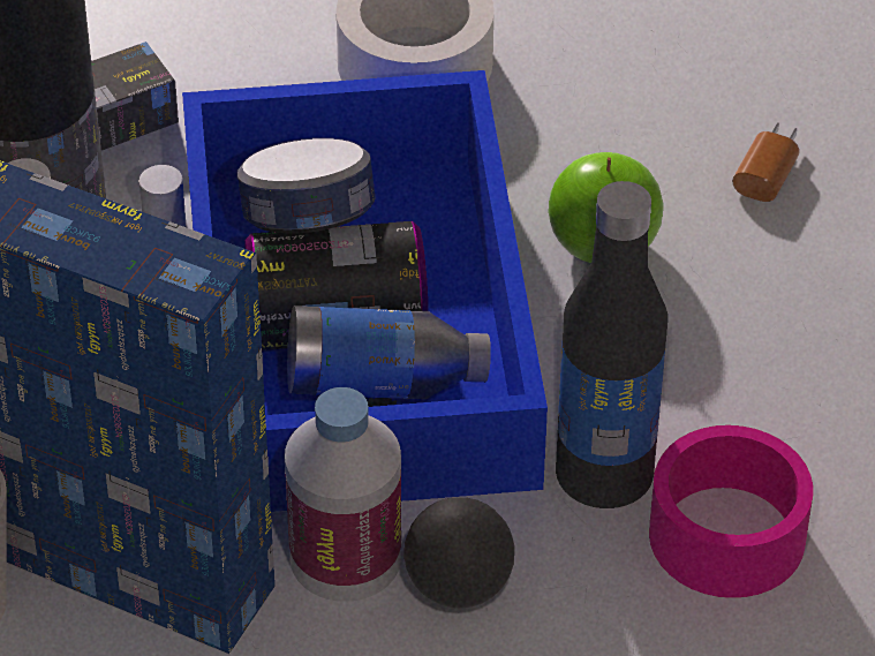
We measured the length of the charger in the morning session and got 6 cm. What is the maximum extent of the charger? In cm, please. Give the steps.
Physical size ~ 6.0 cm (from the question)
There's nothing to calculate: the length is 6.0 cm.
